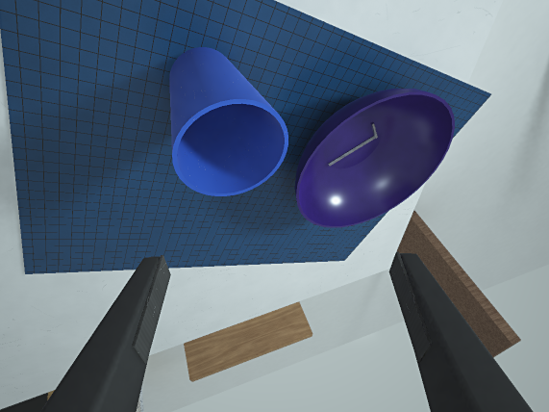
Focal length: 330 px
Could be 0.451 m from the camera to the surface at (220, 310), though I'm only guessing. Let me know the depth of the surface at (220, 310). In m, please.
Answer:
0.617
